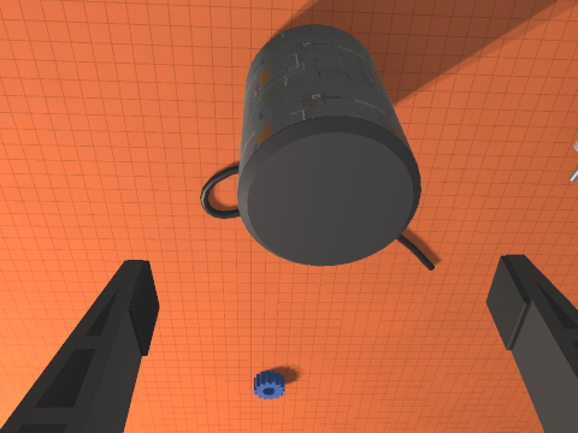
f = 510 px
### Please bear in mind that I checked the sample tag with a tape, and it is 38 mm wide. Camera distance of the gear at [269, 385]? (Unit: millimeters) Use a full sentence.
The camera is separated from the gear at [269, 385] by 446 mm.

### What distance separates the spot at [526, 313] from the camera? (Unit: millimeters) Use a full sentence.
Measured from the camera, the spot at [526, 313] is 124 mm away.

